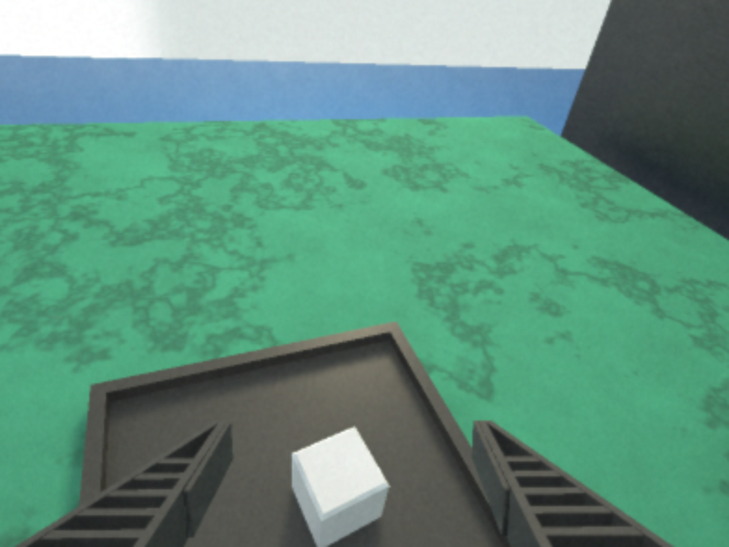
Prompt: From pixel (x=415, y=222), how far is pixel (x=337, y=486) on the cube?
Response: 25.2 centimeters

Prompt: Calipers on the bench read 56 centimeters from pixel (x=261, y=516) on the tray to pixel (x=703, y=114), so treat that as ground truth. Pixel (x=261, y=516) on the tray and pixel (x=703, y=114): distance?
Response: 56 centimeters

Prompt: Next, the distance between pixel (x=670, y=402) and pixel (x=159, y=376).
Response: 26.2 centimeters

